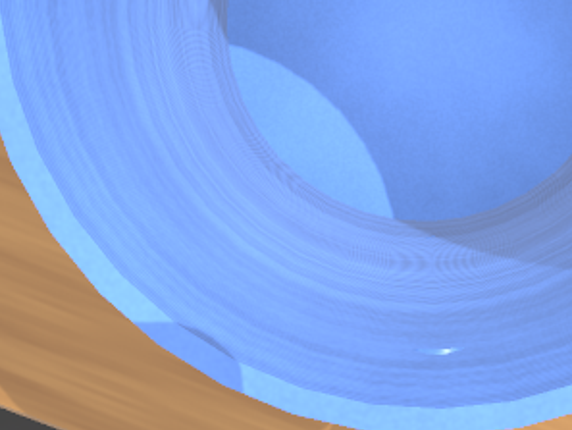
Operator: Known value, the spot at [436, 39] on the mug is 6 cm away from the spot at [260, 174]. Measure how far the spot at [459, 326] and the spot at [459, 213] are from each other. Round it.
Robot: 9 cm
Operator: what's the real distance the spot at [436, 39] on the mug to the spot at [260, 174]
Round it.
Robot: 6 cm
